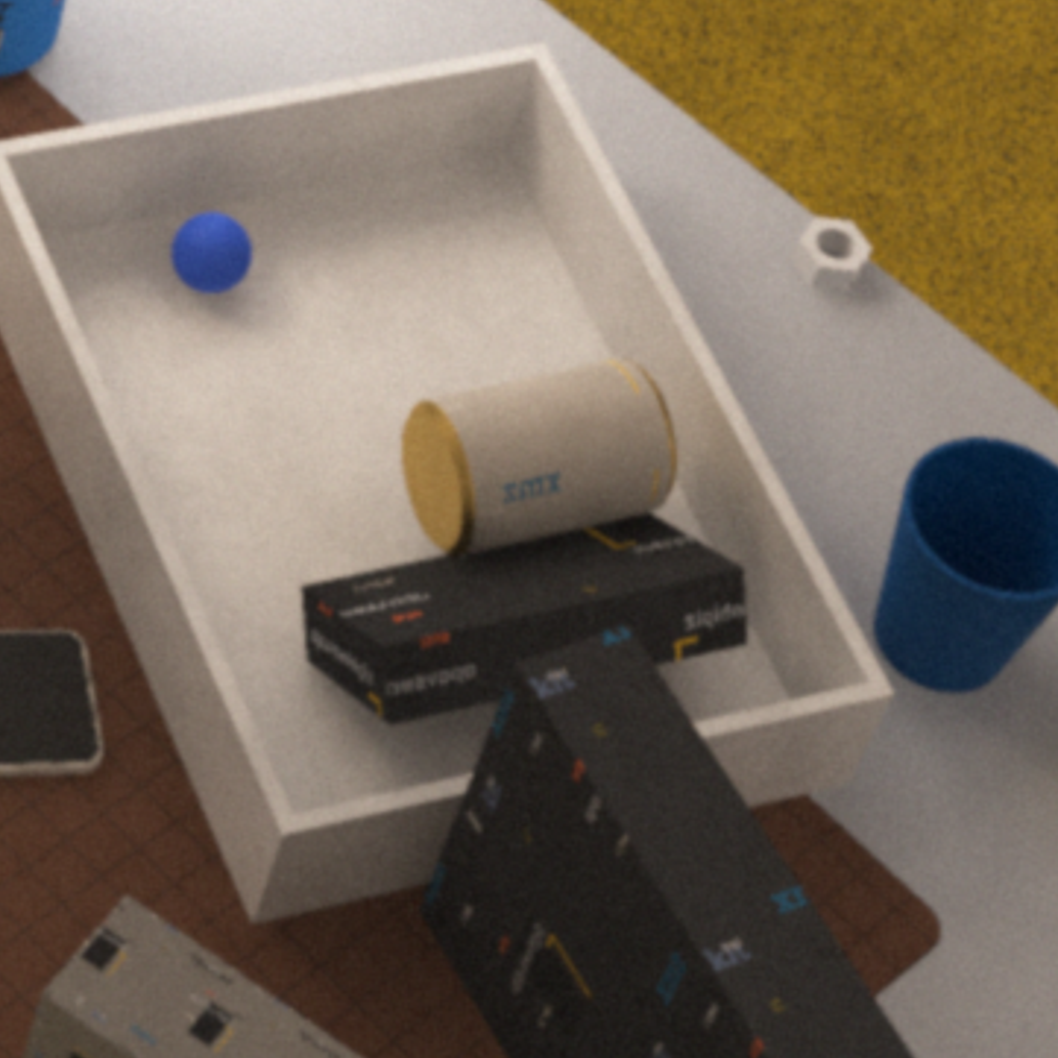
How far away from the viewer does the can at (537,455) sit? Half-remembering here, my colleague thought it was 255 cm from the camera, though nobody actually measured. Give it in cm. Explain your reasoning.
True size: about 12.6 cm
Opposite edges: (406, 485), (672, 427)
Size in the image = sqrt((672 - 406)^2 + (485 - 427)^2) = 272 px
Focal length: about 4620 px
Distance from the camera = focal length * true size / size in the image = 4620 * 12.6 / 272 = 214.0 cm
